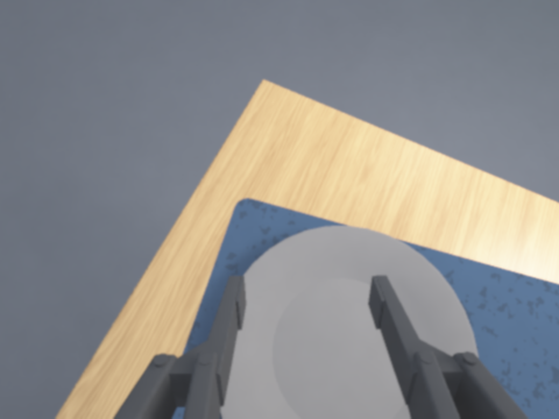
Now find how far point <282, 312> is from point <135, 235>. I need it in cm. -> About 103.1 cm.
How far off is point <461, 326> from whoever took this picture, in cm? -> About 31.3 cm.
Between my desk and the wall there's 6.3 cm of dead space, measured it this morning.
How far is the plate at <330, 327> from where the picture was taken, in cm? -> About 32.8 cm.
